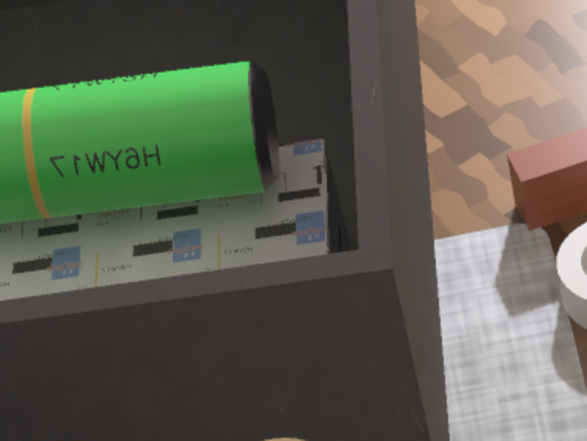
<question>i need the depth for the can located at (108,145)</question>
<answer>902 mm</answer>
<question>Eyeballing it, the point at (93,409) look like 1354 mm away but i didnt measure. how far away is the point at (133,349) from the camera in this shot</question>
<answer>775 mm</answer>
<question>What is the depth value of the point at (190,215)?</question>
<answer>934 mm</answer>
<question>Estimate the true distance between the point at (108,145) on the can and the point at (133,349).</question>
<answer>148 mm</answer>
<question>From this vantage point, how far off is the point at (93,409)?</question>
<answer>797 mm</answer>
